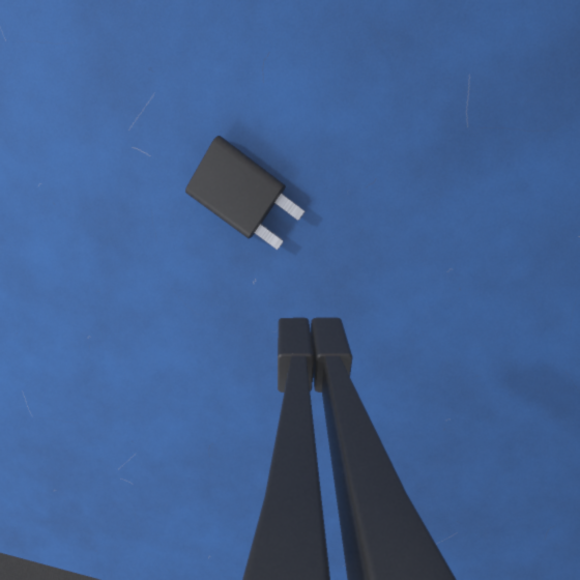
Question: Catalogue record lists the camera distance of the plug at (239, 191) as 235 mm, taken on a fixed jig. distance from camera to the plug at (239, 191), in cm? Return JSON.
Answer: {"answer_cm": 23.5}

